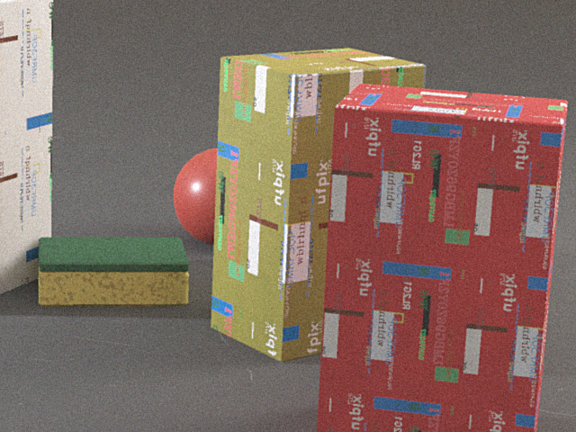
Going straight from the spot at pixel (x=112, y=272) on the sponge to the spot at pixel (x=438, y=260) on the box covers 27.6 cm.
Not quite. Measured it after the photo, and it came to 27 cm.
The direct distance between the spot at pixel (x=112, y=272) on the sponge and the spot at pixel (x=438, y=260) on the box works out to 27 cm.
